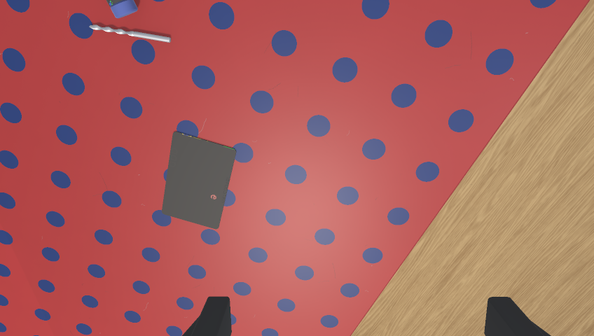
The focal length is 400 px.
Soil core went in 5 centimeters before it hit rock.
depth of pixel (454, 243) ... 123 centimeters.
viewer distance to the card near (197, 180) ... 35 centimeters.
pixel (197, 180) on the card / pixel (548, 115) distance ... 100 centimeters.
